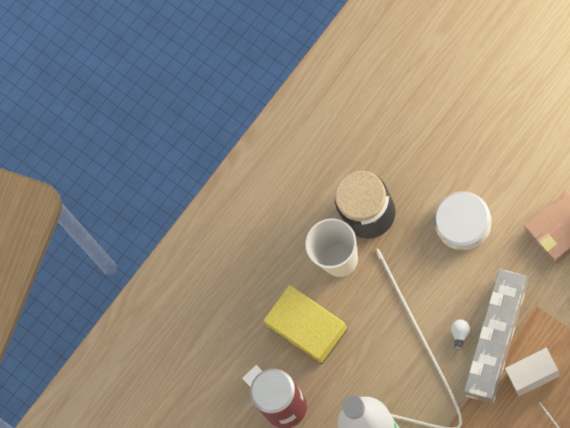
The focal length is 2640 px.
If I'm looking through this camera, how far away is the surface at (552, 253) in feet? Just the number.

12.9

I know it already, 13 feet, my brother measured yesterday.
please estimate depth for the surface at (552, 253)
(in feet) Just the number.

13

